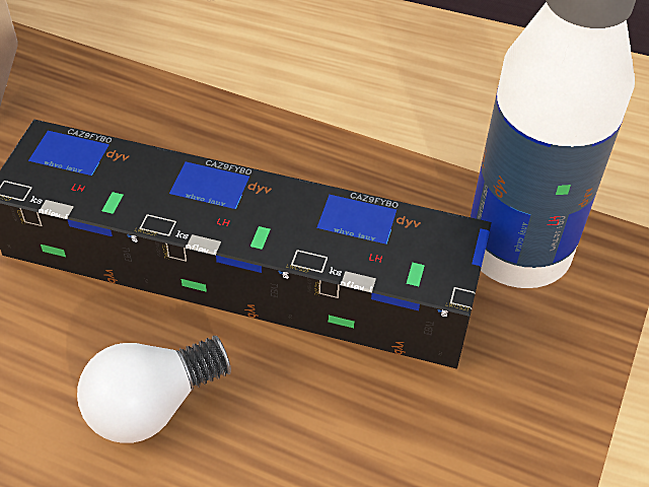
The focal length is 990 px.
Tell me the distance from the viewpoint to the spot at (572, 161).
37 centimeters
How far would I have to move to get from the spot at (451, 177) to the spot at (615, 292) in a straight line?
9.4 centimeters
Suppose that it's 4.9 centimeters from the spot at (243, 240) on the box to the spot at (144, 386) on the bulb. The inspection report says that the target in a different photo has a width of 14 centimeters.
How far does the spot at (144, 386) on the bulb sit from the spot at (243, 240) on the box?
4.9 centimeters
